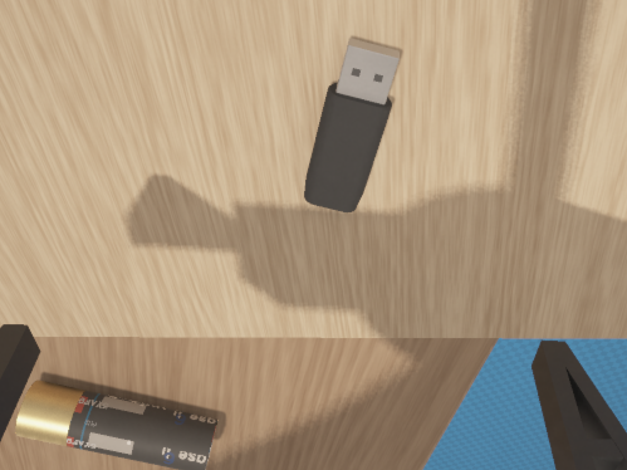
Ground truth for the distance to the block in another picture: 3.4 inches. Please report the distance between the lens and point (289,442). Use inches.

10

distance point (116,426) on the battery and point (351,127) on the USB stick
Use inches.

6

